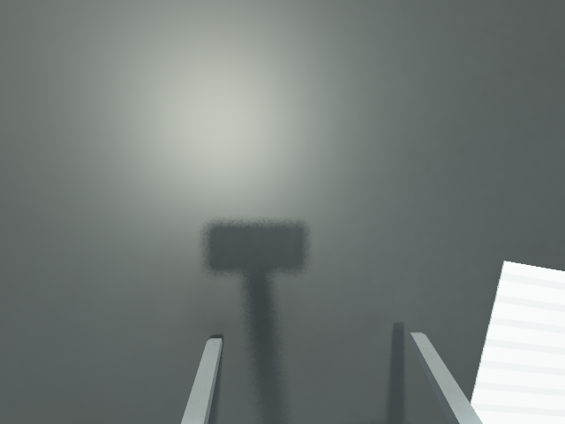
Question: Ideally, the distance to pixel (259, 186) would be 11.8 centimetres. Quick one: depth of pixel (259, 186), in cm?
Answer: 14.6 centimetres

